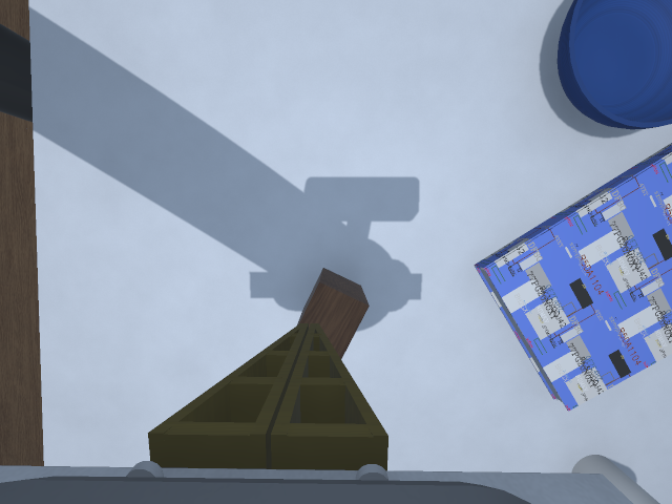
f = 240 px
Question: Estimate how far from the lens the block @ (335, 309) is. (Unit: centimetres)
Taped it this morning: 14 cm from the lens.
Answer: It's 14 cm, as stated.

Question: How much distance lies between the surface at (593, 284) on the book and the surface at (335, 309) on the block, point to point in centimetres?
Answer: Straight line: 18.7 cm.

